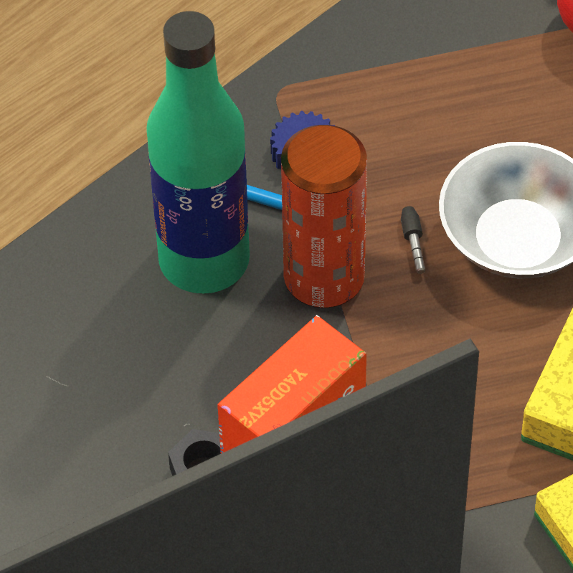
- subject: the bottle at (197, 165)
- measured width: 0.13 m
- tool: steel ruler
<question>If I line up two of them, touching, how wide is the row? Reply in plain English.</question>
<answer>It works out to 0.26 m.</answer>
